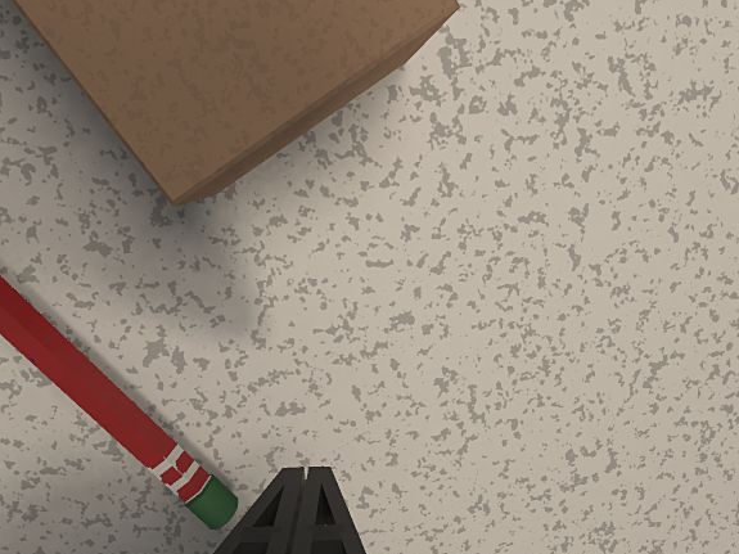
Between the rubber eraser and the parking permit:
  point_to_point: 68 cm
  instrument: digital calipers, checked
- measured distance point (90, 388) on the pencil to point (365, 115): 9.6 cm
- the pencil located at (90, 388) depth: 12 cm
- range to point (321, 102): 8.1 cm
